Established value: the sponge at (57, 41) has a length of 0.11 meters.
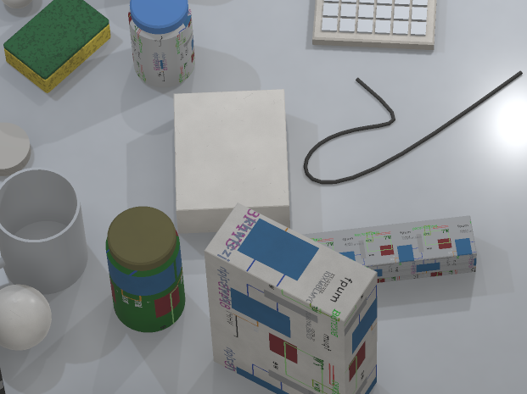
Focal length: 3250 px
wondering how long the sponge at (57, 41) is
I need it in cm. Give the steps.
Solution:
Physical size ≈ 11.0 cm (as stated)
There's nothing to calculate: the length is 11.0 cm.
